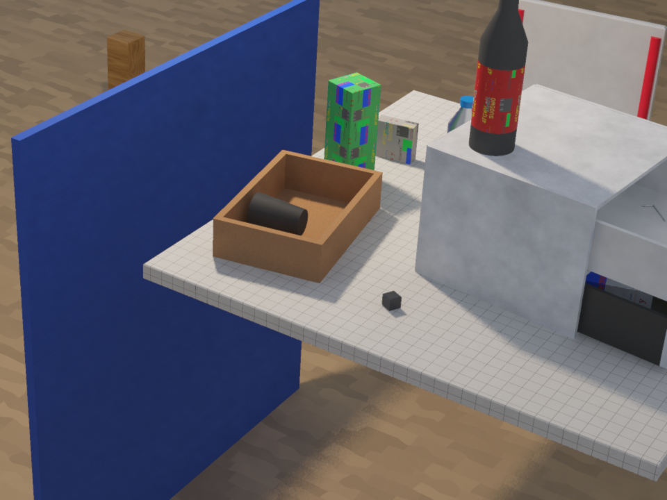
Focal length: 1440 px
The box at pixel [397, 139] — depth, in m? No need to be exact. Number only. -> 2.8
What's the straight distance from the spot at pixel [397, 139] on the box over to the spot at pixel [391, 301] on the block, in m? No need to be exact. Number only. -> 0.6
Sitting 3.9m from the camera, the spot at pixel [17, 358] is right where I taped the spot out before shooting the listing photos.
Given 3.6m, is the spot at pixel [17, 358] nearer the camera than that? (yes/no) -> no
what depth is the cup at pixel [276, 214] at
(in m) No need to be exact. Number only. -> 2.6
